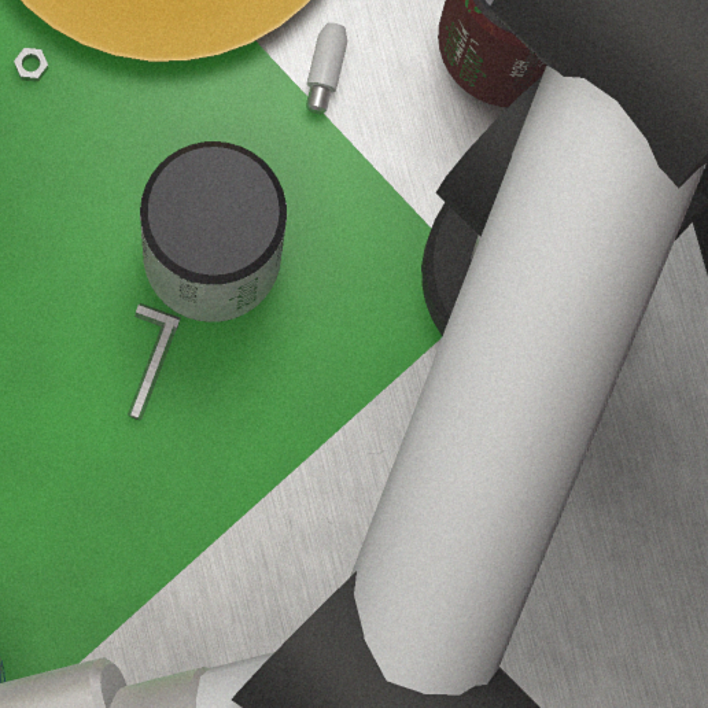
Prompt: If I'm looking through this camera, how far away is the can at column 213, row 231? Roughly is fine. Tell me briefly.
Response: Around 148cm.

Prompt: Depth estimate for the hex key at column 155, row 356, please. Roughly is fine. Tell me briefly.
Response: 158cm.

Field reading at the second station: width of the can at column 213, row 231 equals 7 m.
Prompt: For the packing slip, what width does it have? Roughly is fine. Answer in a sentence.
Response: I think there's been a mix-up: it looks like 7cm, not 7 m.

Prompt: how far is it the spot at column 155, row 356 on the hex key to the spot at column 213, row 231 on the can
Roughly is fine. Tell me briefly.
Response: Approximately 12cm.

